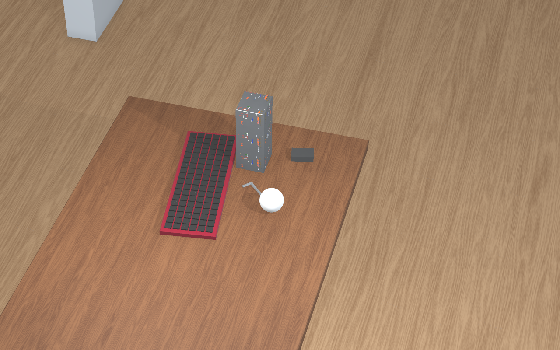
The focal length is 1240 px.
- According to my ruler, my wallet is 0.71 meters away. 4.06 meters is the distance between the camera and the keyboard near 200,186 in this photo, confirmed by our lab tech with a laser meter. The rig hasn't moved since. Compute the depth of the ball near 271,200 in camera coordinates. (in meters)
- about 3.95 meters
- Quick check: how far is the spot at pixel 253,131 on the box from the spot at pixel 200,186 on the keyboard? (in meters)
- about 0.25 meters
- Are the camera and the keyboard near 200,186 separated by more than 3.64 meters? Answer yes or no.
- yes
